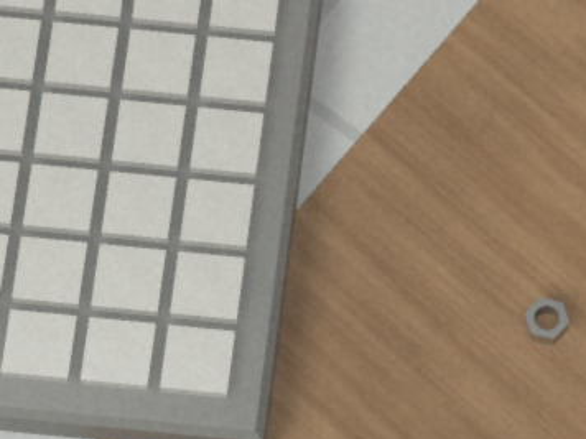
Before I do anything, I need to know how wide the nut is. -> The nut: about 10 mm.
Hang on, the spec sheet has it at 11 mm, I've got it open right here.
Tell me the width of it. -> 11 mm, going by the figure you gave.
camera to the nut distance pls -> The camera is 1220 mm from the nut.
